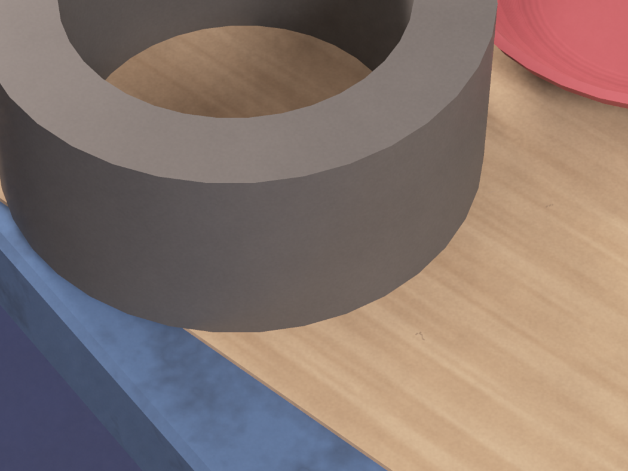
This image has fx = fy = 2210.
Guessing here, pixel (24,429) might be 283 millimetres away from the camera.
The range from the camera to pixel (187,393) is 463 millimetres.
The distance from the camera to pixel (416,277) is 482 millimetres.
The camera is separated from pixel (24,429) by 1517 millimetres.
